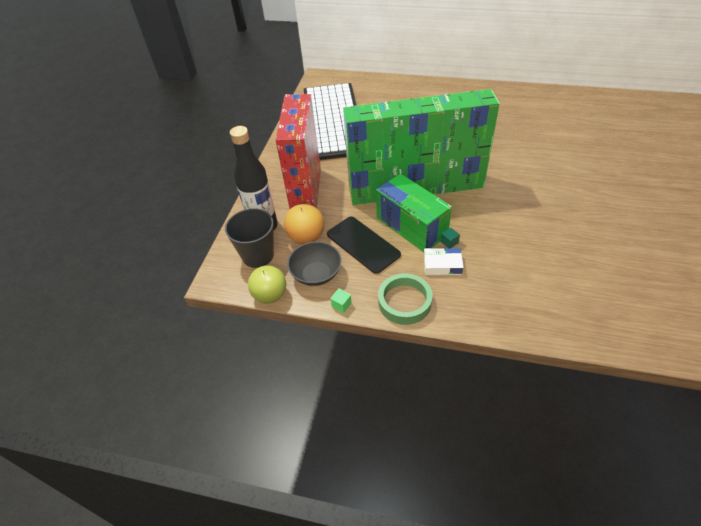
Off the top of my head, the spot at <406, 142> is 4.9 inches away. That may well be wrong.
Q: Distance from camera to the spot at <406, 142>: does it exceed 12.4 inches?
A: Yes
